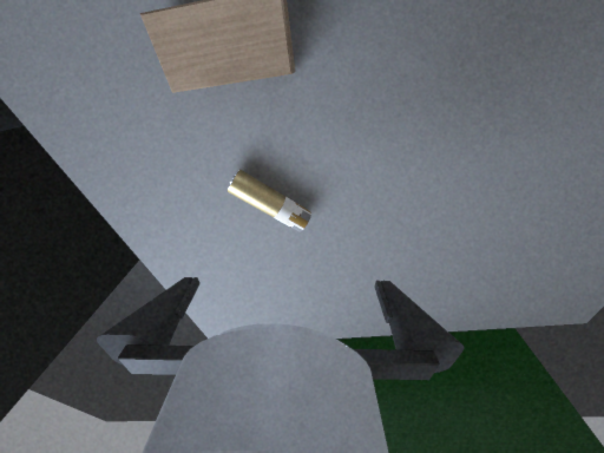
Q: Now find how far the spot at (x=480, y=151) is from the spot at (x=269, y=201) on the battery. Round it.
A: 17 cm
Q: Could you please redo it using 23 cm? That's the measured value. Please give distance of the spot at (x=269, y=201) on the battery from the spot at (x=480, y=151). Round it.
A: 23 cm
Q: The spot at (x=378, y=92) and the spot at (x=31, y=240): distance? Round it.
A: 87 cm
